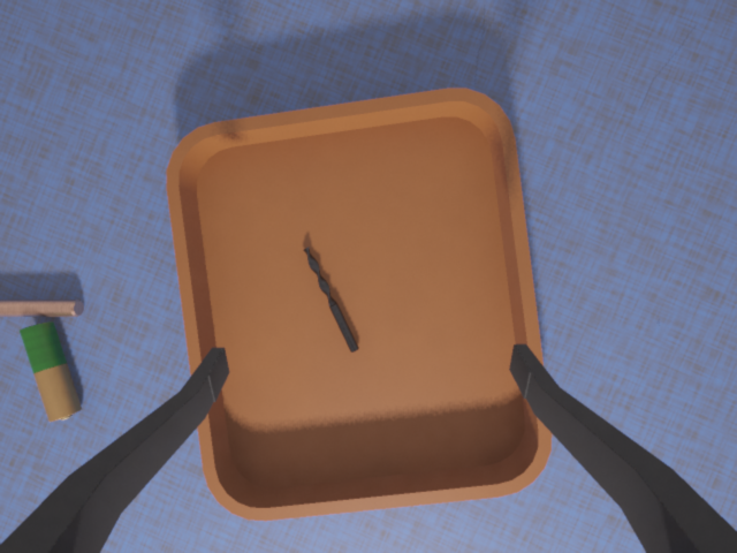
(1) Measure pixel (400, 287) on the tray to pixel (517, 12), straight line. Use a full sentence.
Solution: Measured point to point, pixel (400, 287) on the tray and pixel (517, 12) are 0.154m apart.
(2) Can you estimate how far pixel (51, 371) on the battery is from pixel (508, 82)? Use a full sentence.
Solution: The distance from pixel (51, 371) on the battery to pixel (508, 82) is 0.278m.
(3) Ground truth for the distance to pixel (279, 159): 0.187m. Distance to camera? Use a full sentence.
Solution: The distance between the lens and pixel (279, 159) is 0.187m.
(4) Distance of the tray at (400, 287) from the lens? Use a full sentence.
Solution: Seen from the camera, the tray at (400, 287) lies at a depth of 0.185m.
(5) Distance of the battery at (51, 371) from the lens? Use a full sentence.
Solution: The battery at (51, 371) has a depth from the camera of 0.184m.
